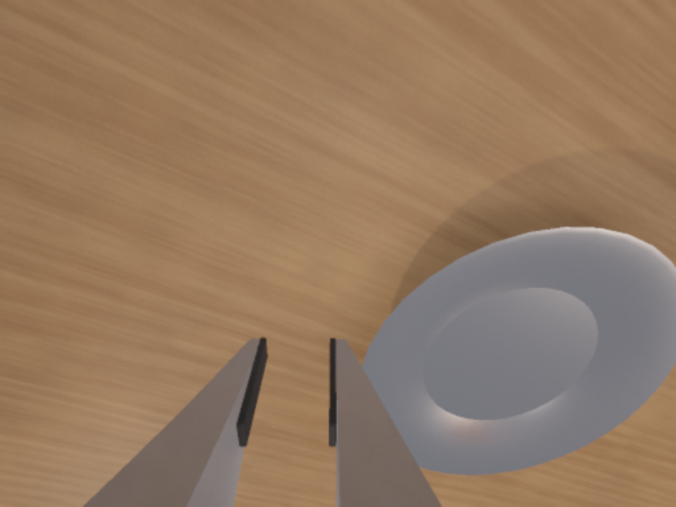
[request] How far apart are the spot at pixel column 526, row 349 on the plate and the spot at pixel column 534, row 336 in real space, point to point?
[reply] They're about 1 centimeter apart.
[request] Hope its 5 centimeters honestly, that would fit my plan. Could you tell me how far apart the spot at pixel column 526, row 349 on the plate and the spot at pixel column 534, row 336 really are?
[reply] Close to 1 centimeter.
